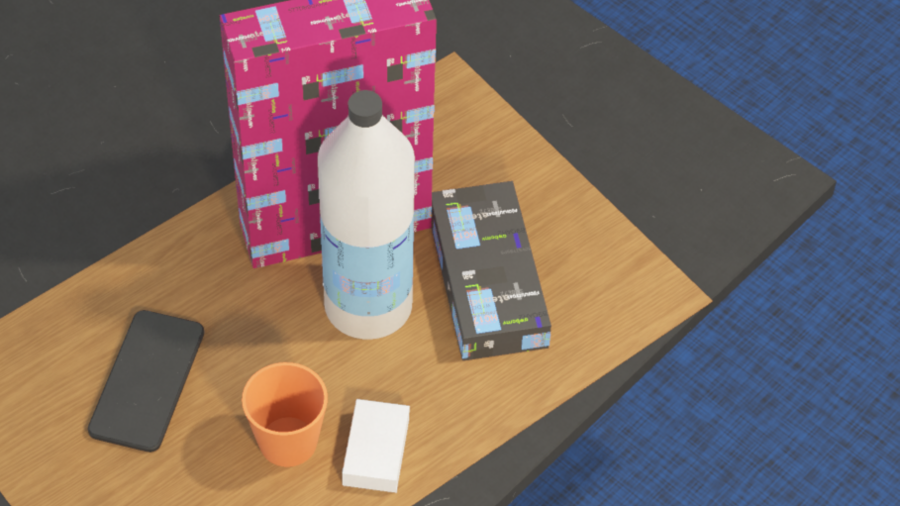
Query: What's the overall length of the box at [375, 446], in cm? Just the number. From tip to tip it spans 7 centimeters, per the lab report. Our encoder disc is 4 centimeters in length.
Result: 7
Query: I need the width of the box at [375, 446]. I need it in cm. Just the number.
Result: 4
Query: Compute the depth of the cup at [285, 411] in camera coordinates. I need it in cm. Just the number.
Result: 167
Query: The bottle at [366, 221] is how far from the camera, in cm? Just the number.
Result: 159
